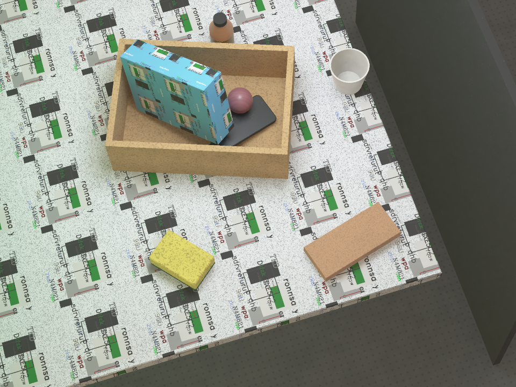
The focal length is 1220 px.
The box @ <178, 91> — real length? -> 0.25 m
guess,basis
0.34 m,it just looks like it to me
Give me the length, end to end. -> 0.25 m
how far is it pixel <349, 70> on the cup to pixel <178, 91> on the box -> 0.42 m
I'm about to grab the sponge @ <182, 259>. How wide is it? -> 0.08 m
